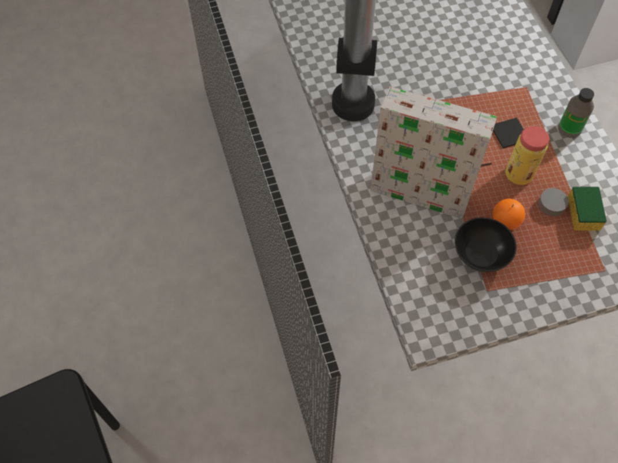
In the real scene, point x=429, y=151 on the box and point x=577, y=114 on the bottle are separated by 1.4 ft, point to point.
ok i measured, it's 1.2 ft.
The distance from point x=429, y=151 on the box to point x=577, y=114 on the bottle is 1.2 ft.
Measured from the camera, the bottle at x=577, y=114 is 4.6 ft away.
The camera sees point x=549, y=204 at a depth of 4.5 ft.
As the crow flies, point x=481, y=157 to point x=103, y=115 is 5.3 ft.
